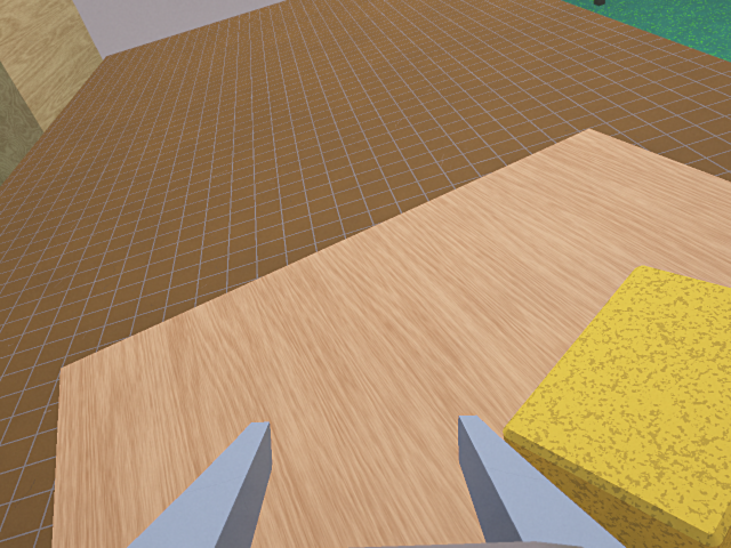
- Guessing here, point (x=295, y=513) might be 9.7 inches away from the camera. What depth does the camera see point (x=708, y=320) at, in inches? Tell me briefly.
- The depth of point (x=708, y=320) is 7.4 inches.
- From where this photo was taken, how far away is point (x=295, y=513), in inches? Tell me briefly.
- The distance between the lens and point (x=295, y=513) is 8.2 inches.
